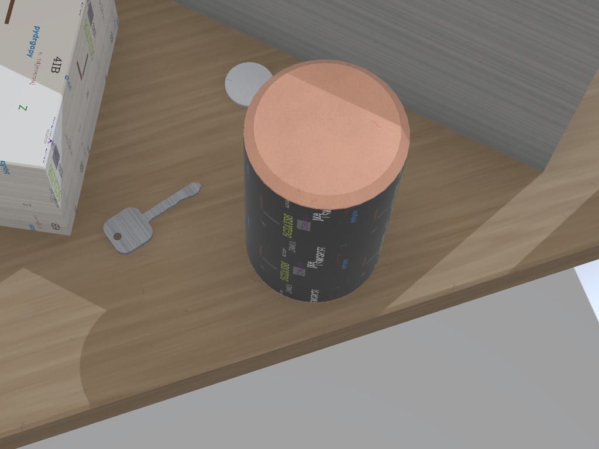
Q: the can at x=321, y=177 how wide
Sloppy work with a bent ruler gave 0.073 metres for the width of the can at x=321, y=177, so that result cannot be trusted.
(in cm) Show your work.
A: Depth ≈ 48.3 cm
Edges: (244, 181), (400, 181)
Span in pixels = 400 - 244 = 156 px
Focal length ≈ 1200 px
True span = depth × span in pixels / focal length = 48.3 × 156 / 1200 = 6.3 cm
